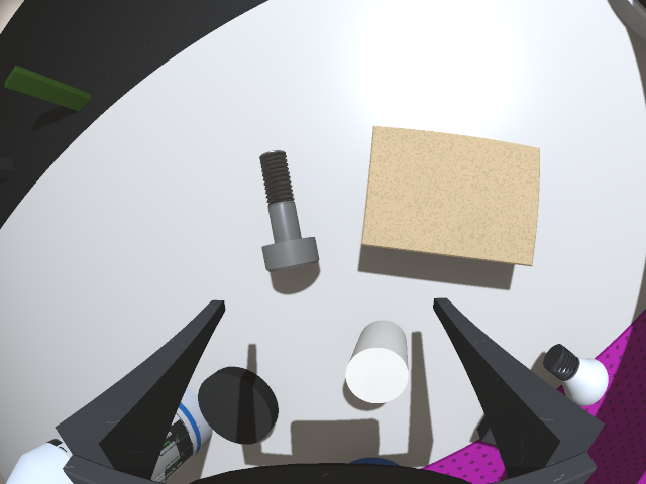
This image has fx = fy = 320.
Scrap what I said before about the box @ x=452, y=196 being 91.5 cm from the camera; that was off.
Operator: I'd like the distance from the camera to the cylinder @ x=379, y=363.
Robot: around 13.6 cm
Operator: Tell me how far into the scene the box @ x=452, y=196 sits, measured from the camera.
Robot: around 14.8 cm
